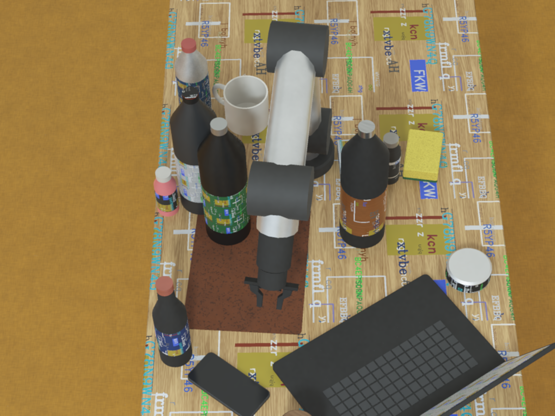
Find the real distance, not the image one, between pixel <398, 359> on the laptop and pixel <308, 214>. around 0.36 m
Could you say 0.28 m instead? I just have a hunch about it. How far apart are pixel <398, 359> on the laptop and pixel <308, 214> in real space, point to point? around 0.36 m
